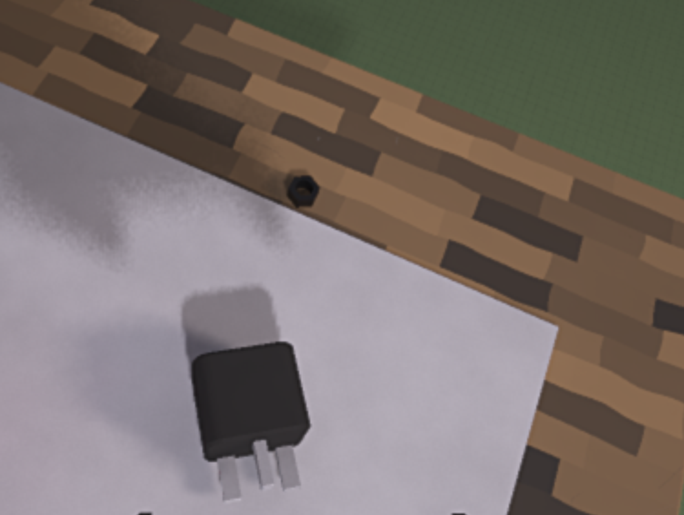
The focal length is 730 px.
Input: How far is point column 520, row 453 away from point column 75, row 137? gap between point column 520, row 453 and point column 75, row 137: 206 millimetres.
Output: 206 millimetres.
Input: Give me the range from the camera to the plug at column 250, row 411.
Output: About 217 millimetres.
